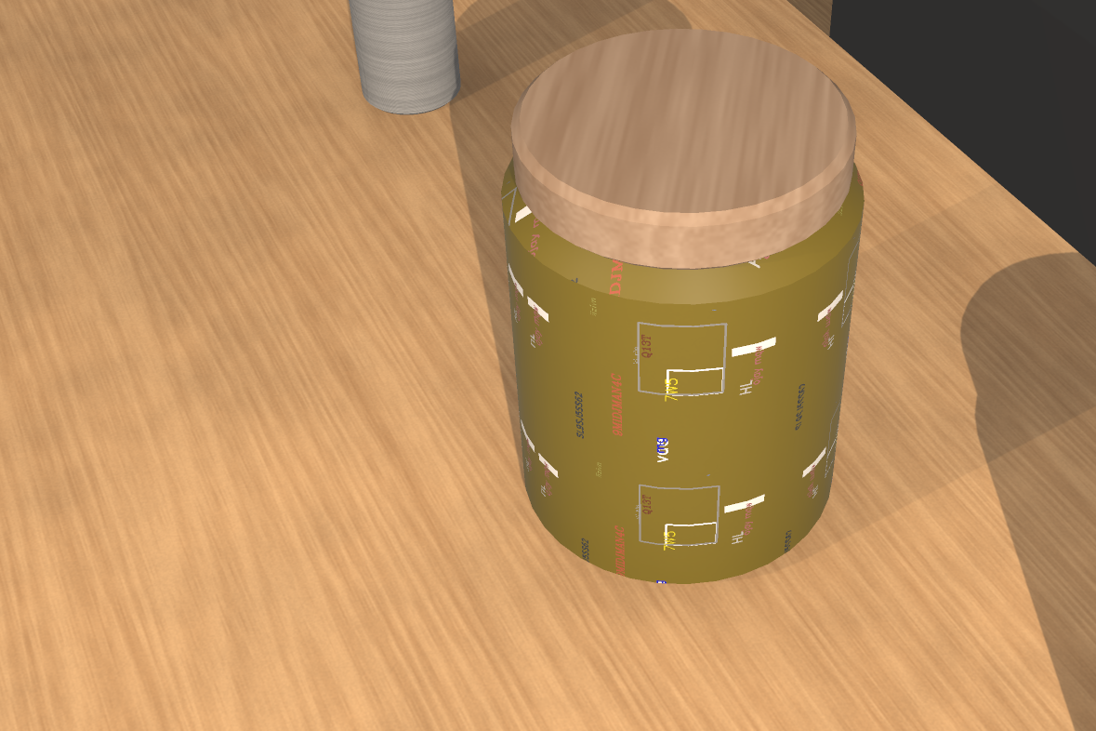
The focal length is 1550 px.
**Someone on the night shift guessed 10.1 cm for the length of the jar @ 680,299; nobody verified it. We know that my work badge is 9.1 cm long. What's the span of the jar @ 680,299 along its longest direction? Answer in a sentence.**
I make the jar @ 680,299 about 13.6 cm.

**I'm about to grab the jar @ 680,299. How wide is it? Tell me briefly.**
8 cm

